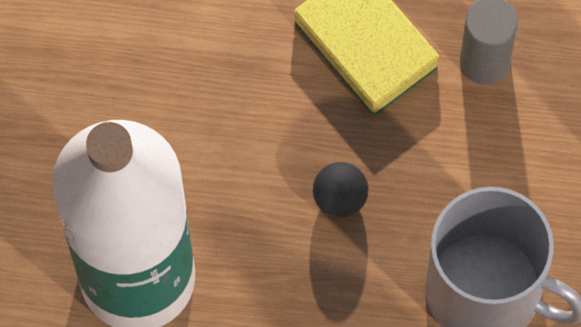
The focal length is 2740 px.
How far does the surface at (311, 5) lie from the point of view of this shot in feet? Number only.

7

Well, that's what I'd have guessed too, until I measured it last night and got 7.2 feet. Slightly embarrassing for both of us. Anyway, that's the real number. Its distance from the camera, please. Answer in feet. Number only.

7.2

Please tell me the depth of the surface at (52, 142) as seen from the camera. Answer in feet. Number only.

7.2

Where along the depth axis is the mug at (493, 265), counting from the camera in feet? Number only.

7

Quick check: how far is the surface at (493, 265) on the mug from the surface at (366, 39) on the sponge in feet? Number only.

0.7

